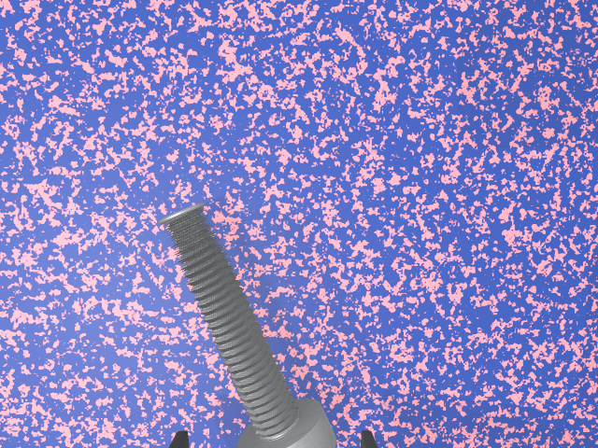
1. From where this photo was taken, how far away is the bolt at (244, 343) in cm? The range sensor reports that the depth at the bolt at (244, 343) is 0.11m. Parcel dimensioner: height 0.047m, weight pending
11 cm.
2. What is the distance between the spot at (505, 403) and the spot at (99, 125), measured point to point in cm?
12.9 cm.
